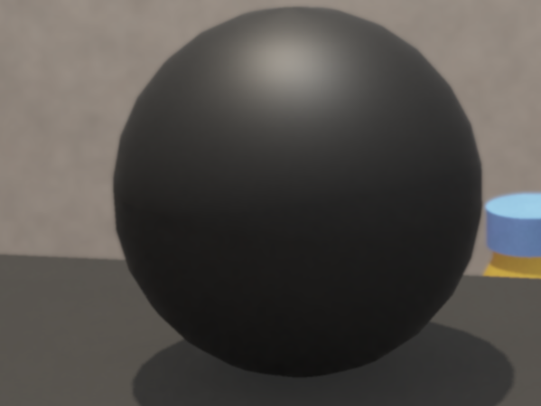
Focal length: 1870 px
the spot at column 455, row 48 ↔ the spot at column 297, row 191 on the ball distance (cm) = 280.3
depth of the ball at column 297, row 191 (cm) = 30.5
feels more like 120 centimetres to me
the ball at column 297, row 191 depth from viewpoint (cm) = 30.5
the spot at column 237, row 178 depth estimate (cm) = 30.6
